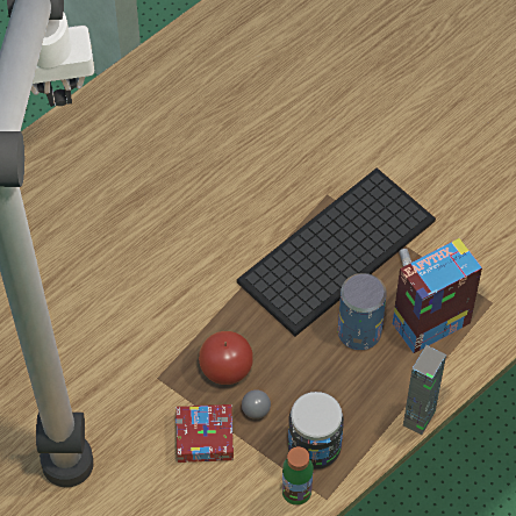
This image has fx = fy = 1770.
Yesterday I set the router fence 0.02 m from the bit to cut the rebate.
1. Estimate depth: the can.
Around 2.55 m.
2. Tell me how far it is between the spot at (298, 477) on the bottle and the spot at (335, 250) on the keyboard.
Around 0.43 m.
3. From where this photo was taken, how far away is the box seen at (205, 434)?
Around 2.56 m.
